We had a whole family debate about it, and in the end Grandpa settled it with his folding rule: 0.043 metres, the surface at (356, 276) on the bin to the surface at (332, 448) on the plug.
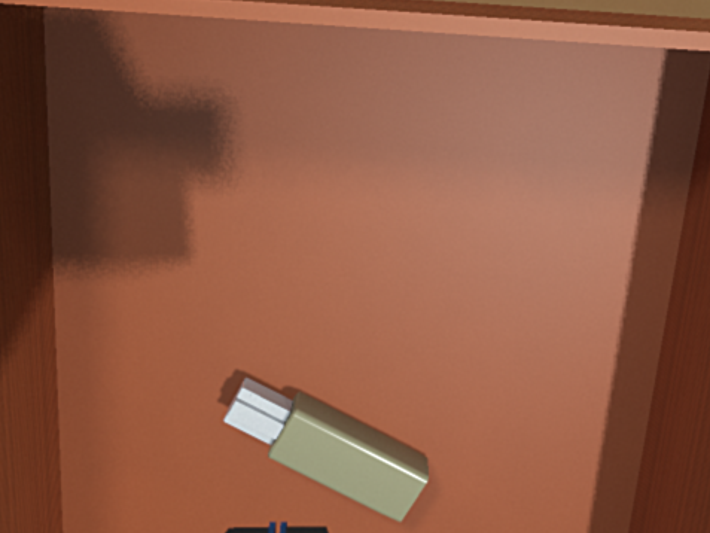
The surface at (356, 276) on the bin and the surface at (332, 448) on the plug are 0.043 metres apart.
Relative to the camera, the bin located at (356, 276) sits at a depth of 0.225 metres.
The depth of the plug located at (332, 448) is 0.228 metres.
